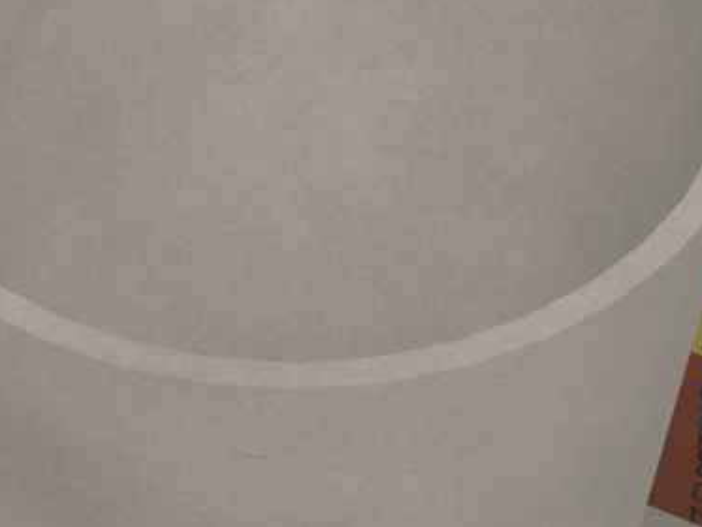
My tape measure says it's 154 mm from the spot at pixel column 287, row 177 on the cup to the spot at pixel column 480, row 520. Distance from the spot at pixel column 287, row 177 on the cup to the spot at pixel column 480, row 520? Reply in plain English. The vector from the spot at pixel column 287, row 177 on the cup to the spot at pixel column 480, row 520 has a length of 154 mm.
